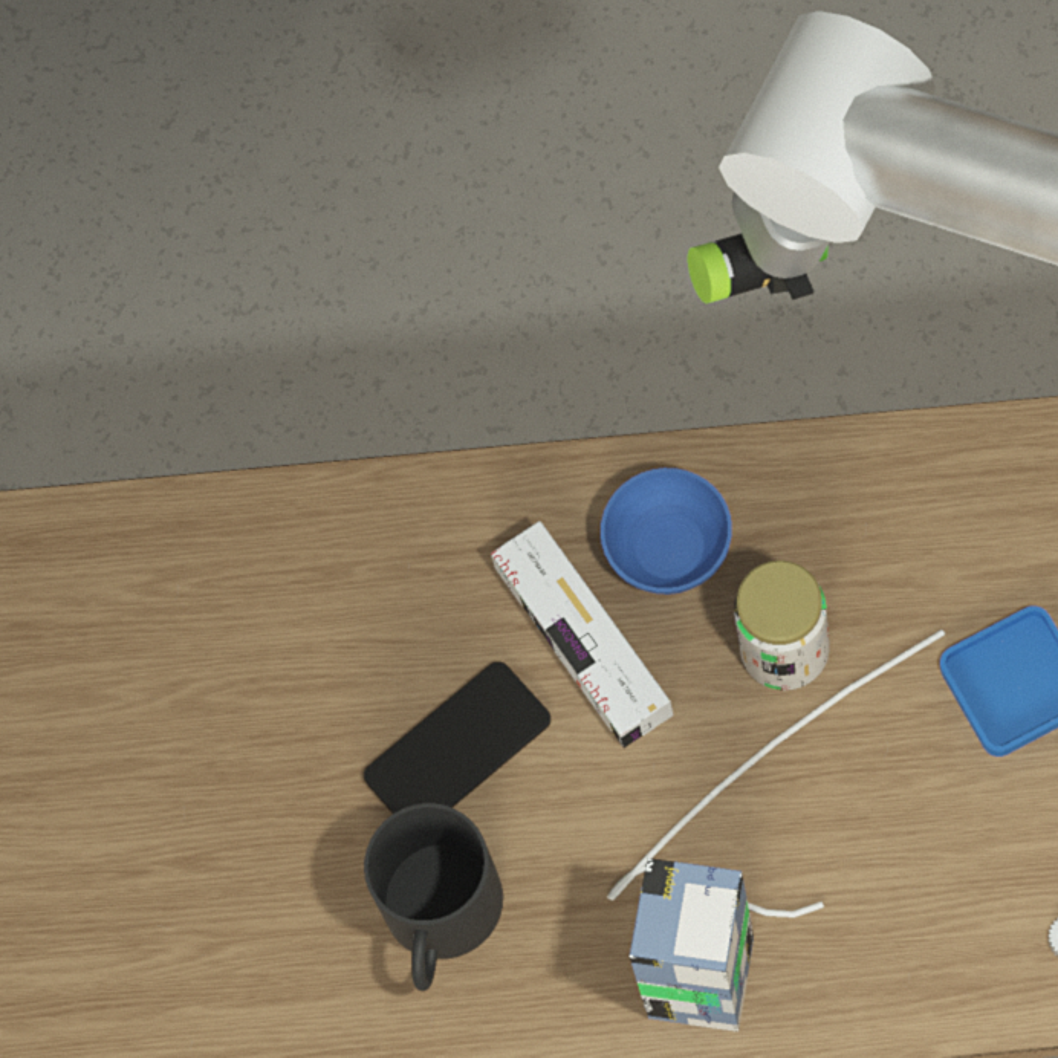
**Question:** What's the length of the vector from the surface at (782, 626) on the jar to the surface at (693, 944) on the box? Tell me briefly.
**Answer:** Just about 0.9 feet.

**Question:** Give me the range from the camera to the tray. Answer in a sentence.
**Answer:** I'd estimate 10.1 feet.

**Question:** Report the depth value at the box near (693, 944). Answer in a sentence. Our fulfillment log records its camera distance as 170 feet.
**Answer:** It looks closer to 9.2 feet, so I'd double-check that 170 feet.

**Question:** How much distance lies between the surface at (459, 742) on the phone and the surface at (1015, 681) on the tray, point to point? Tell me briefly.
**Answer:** Looks like 1.4 feet.

